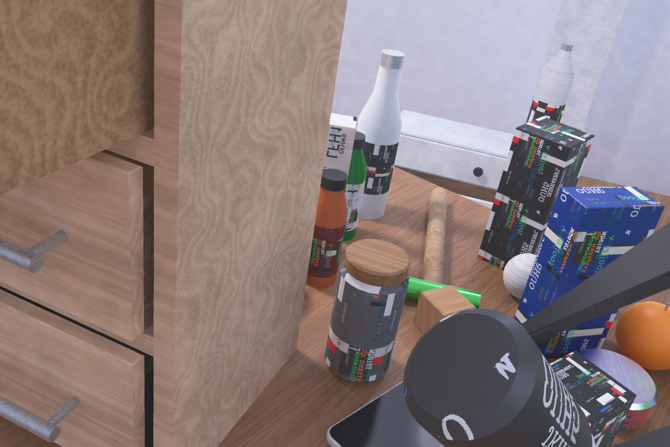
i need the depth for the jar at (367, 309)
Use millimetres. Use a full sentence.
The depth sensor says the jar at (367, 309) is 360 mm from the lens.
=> The camera is separated from the jar at (367, 309) by 360 mm.
